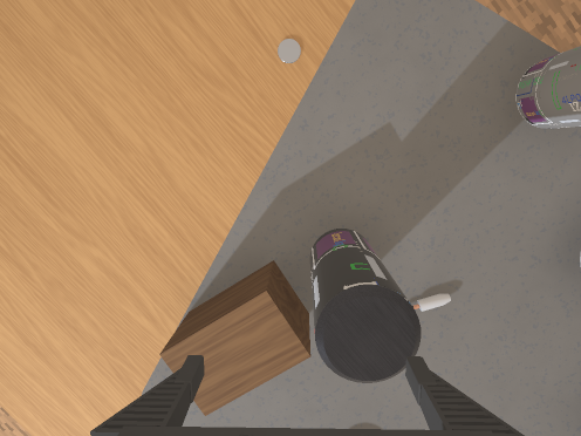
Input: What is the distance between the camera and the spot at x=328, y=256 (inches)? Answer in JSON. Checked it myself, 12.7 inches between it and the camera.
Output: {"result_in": 12.7}
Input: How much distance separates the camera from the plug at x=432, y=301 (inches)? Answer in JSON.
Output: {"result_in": 16}
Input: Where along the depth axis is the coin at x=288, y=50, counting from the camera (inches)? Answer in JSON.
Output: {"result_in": 14.6}
